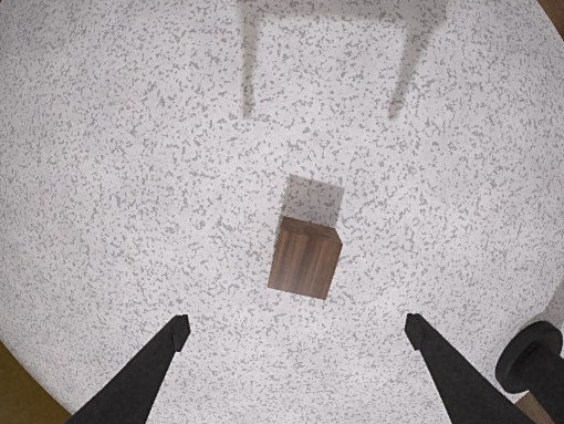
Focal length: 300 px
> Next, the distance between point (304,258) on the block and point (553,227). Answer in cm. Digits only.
24.1
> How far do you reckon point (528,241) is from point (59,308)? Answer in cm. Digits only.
45.7
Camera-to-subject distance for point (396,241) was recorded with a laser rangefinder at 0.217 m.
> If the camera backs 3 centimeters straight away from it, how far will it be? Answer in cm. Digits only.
24.7
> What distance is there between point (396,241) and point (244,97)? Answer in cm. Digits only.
15.2
